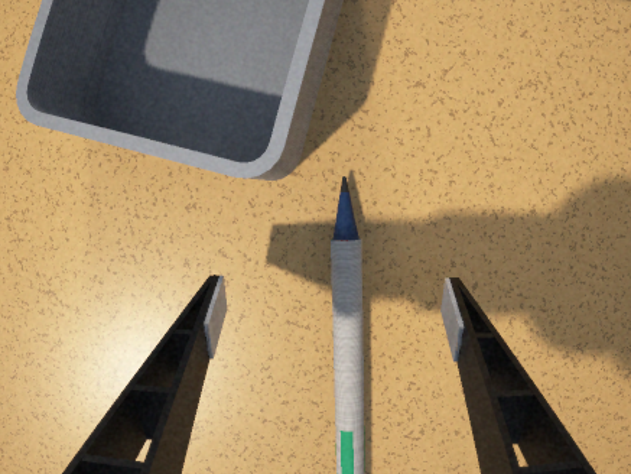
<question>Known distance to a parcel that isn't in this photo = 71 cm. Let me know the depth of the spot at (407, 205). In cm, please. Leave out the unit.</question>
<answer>19</answer>
